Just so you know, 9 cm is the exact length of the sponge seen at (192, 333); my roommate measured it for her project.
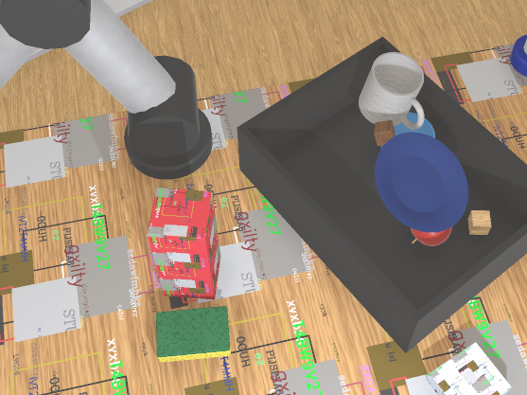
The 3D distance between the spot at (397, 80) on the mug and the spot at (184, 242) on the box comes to 41 cm.
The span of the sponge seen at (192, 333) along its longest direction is 9 cm.
